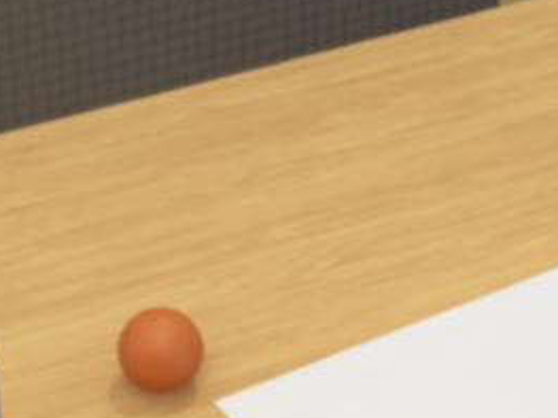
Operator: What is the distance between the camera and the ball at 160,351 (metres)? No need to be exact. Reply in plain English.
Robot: The camera is separated from the ball at 160,351 by 1.17 metres.
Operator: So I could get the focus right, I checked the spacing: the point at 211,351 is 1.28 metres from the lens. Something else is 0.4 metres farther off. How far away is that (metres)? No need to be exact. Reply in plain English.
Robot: It works out to 1.68 metres.
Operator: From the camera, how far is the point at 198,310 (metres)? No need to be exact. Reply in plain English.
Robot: The distance between the lens and the point at 198,310 is 1.31 metres.
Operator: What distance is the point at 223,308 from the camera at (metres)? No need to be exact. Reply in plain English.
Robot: The distance between the lens and the point at 223,308 is 1.31 metres.
